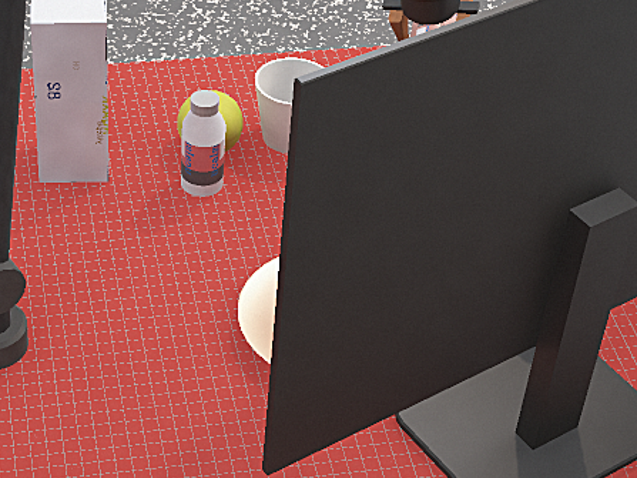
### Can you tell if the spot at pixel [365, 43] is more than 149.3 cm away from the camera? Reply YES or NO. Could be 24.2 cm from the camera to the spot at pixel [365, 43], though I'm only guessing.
YES.

